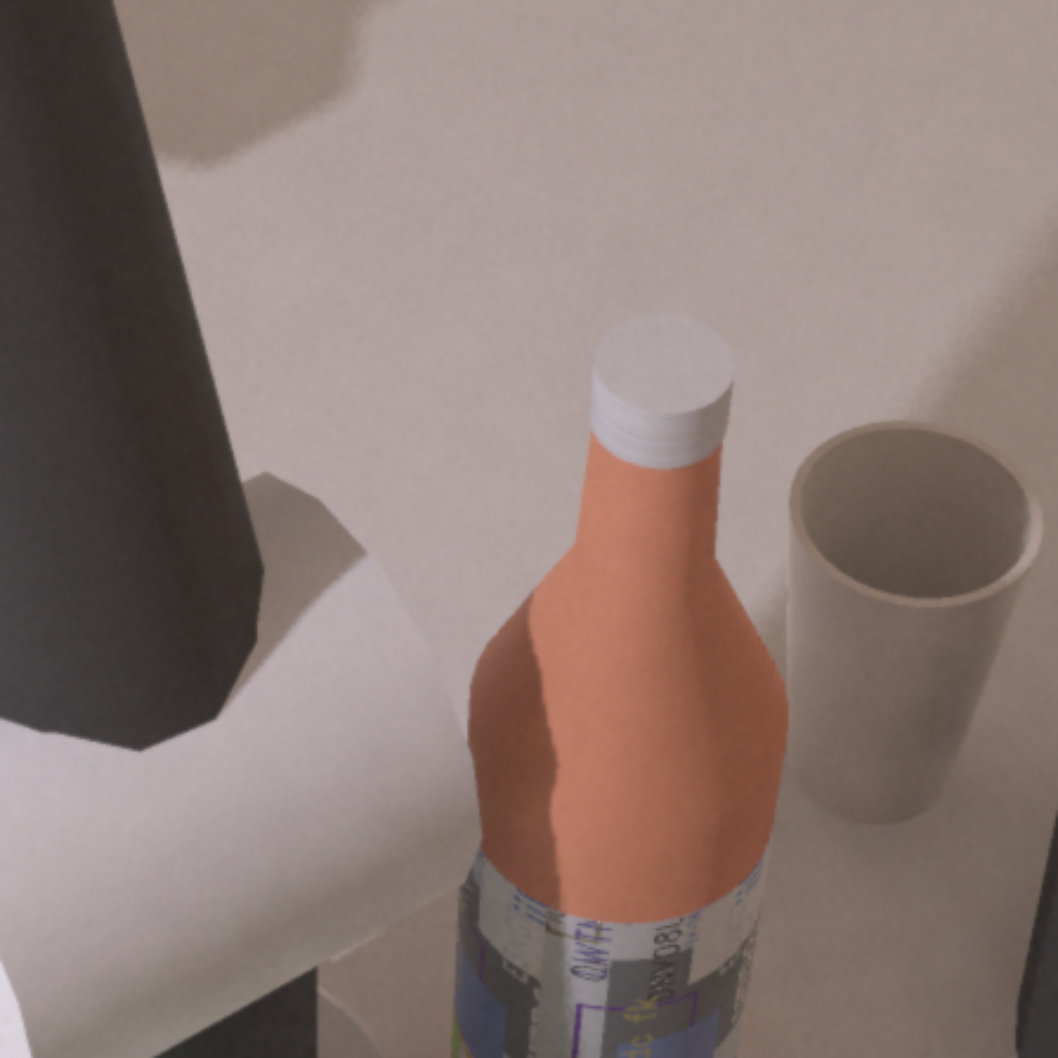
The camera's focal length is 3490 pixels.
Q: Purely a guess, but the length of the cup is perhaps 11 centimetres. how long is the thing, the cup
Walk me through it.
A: Distance ≈ 101.3 cm
Edge pixels: (913, 816), (917, 422)
Span in pixels = √((917 − 913)² + (816 − 422)²) = 394 px
Real span = distance × span in pixels ÷ focal length = 101.3 × 394 ÷ 3490 = 11.4 cm
